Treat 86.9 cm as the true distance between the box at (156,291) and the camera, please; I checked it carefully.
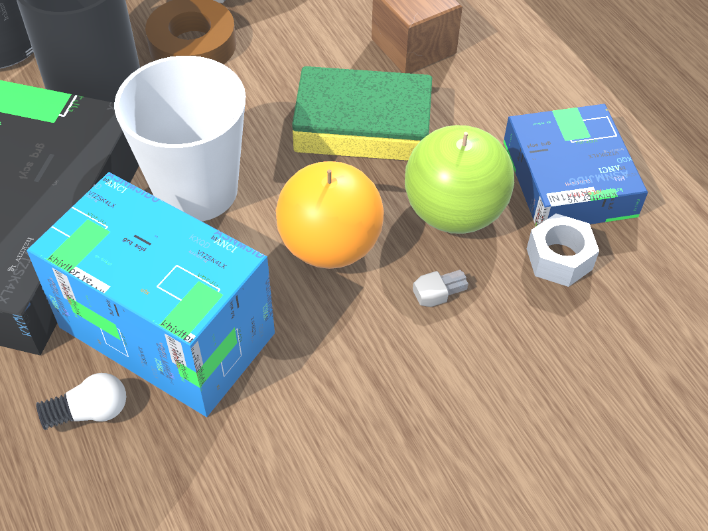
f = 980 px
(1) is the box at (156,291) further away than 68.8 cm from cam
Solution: yep
